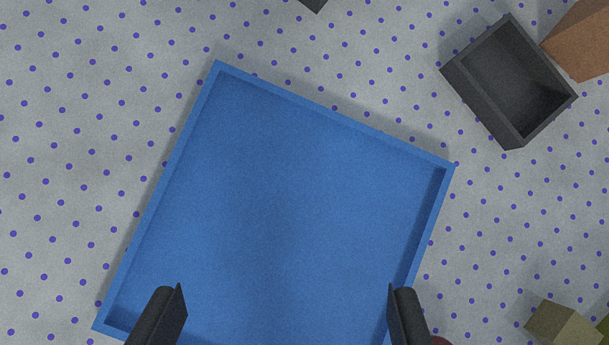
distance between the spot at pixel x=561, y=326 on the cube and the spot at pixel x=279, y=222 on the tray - 257 mm
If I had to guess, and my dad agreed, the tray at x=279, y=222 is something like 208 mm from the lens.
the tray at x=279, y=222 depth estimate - 307 mm
